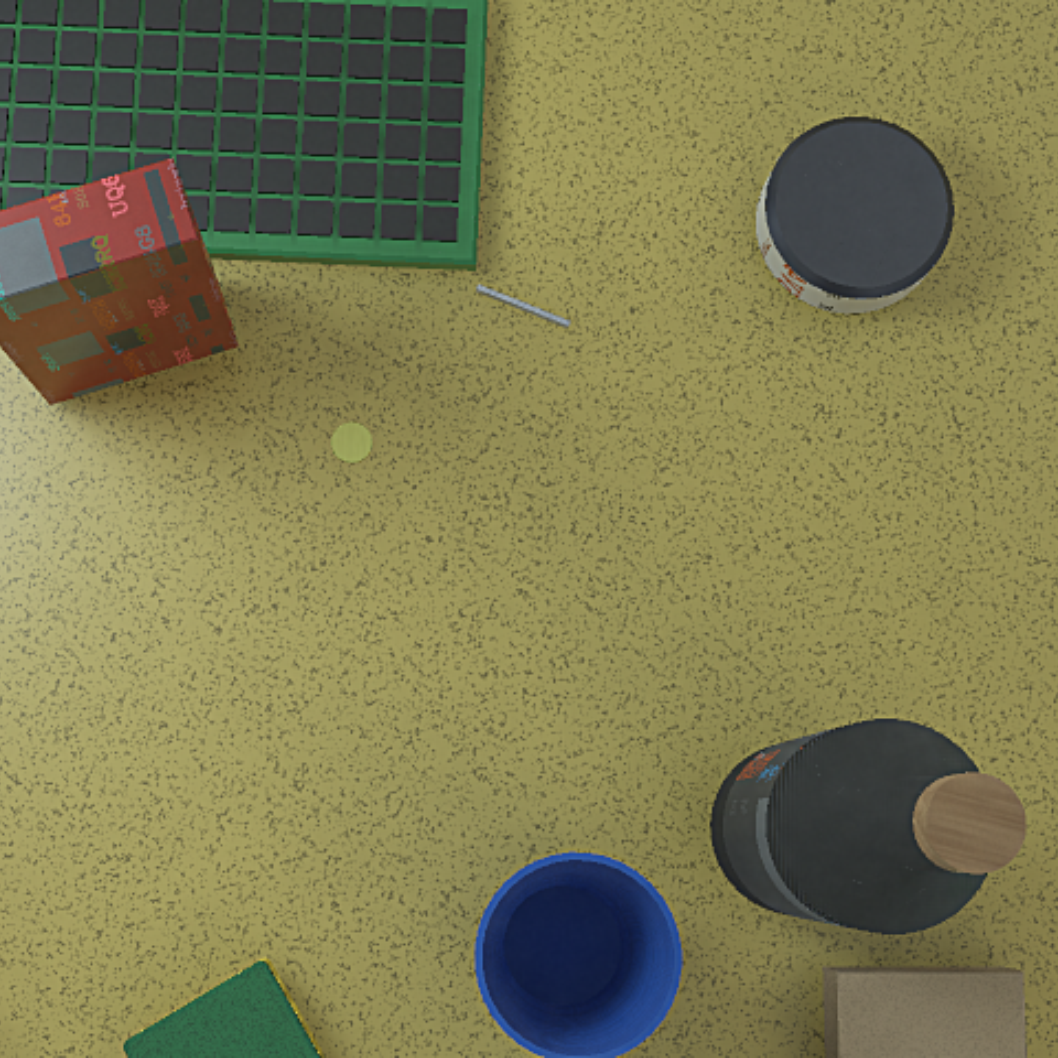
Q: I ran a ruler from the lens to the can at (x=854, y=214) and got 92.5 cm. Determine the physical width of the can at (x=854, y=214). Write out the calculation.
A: Distance from the camera ≈ 92.5 cm (from the question)
Opposite edges: (783, 284), (923, 144)
Size in pixels = √((923 − 783)² + (284 − 144)²) = 198 px
Focal length ≈ 2050 px
Physical size = distance from the camera × size in pixels / focal length = 92.5 × 198 / 2050 = 8.9 cm
